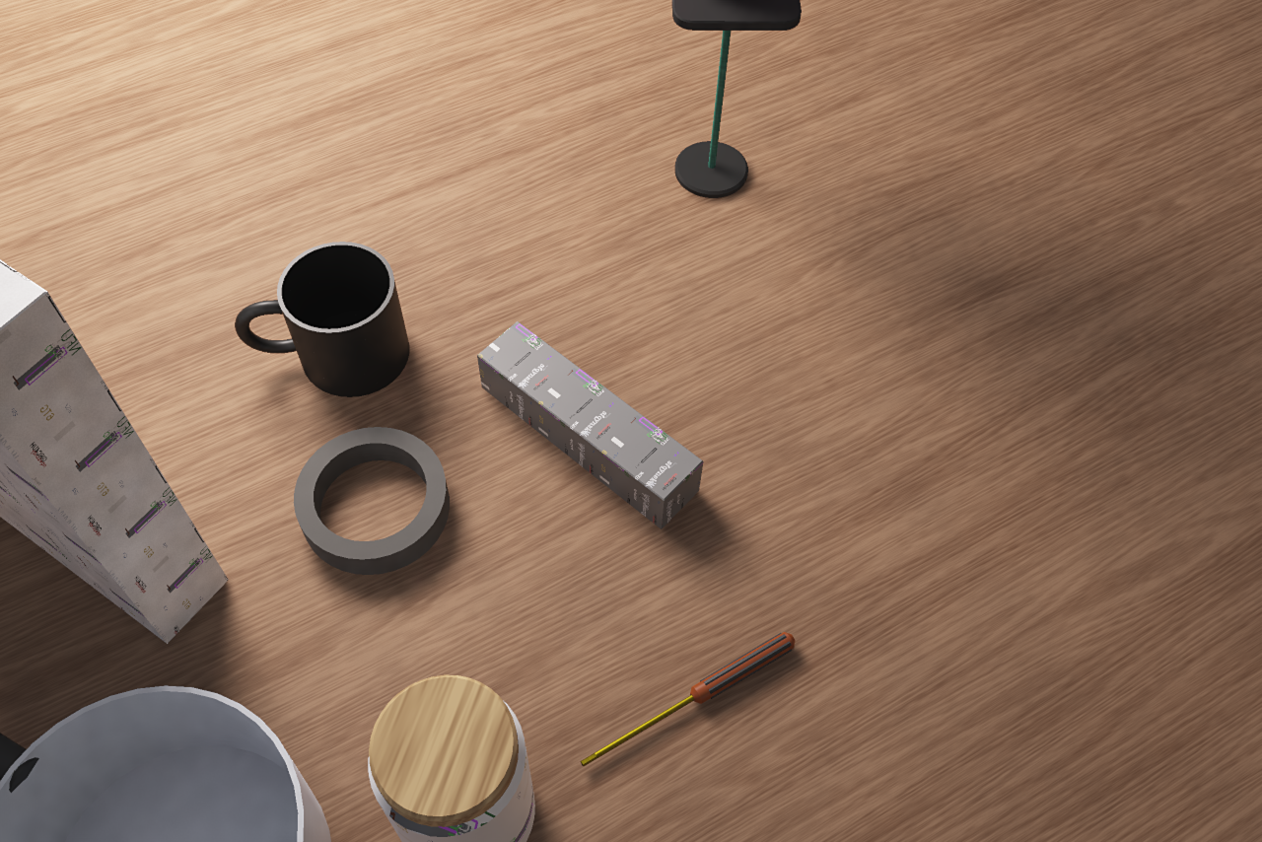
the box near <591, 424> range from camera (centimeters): 81.5
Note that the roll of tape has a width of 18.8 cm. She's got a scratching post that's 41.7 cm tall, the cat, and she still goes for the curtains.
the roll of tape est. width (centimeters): 18.8
